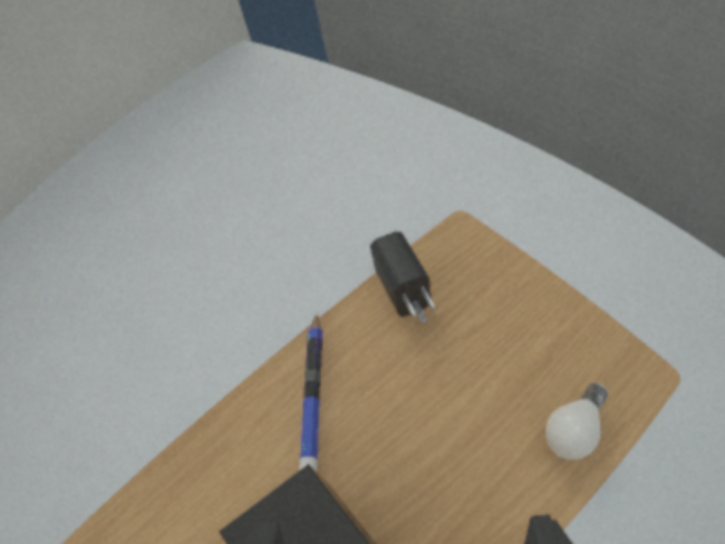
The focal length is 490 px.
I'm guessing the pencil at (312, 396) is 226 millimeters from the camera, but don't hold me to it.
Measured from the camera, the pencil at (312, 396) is 293 millimeters away.
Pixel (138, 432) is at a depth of 308 millimeters.
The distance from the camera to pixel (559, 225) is 360 millimeters.
